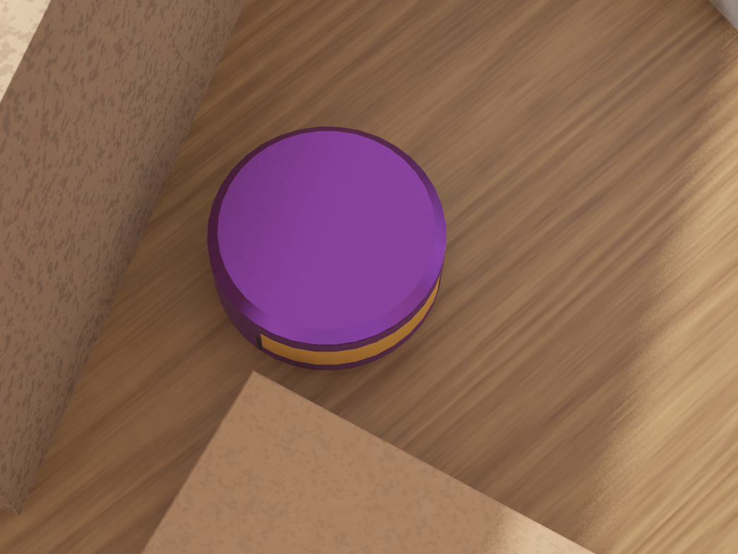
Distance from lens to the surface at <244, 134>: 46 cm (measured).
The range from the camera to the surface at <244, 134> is 46 cm.
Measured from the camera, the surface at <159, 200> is 45 cm away.
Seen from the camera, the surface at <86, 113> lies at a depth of 36 cm.
